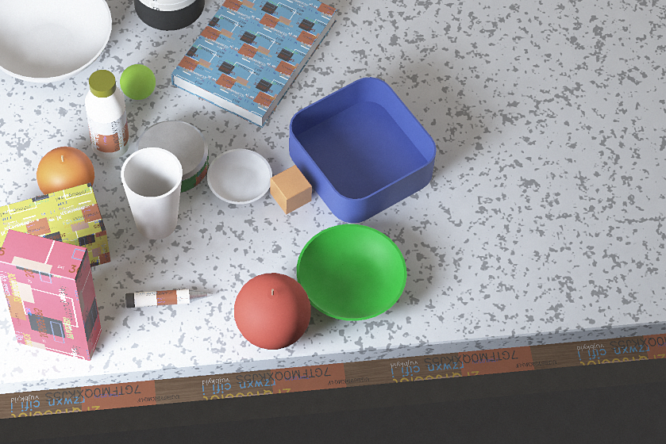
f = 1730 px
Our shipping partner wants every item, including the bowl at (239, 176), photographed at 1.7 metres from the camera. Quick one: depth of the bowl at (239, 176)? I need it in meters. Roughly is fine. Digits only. 2
